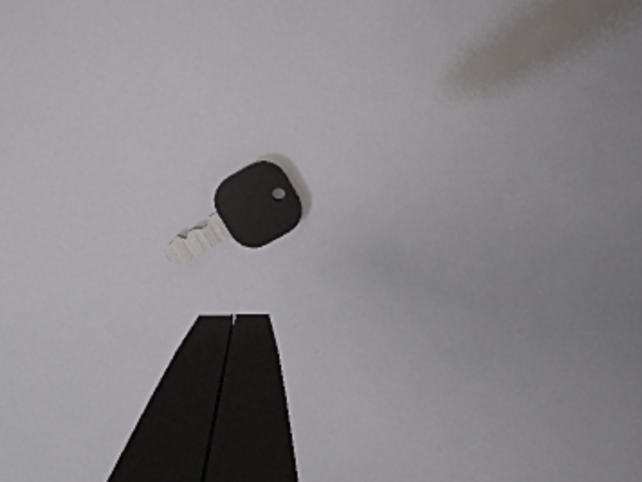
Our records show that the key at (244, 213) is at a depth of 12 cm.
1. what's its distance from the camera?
12 cm
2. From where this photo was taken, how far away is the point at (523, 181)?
about 12 cm
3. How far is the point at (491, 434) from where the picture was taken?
about 14 cm
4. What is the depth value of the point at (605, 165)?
about 13 cm
